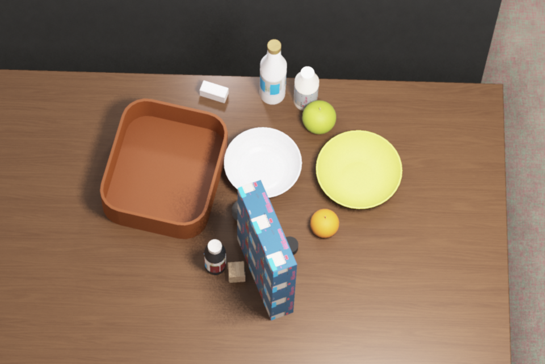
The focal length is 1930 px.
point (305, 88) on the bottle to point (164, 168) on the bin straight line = 37 centimetres
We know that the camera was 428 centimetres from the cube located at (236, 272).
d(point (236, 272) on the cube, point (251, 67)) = 90 centimetres
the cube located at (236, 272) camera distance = 428 centimetres
